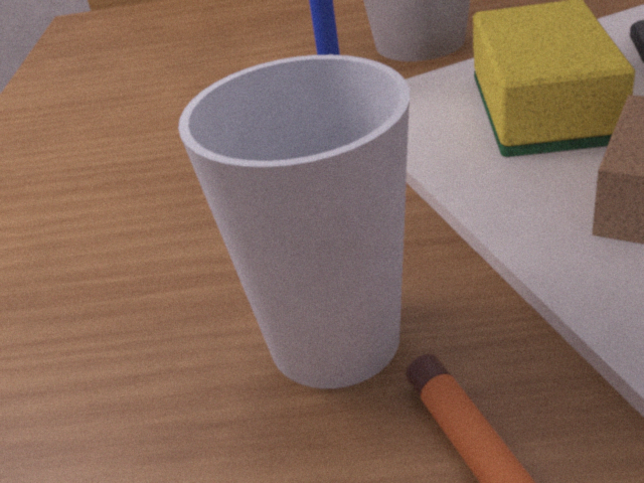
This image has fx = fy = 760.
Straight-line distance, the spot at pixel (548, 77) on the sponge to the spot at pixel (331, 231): 7 inches.
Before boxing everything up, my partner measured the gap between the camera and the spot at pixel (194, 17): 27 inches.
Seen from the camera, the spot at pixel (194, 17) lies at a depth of 27 inches.
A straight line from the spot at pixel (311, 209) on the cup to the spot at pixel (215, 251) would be 6 inches long.
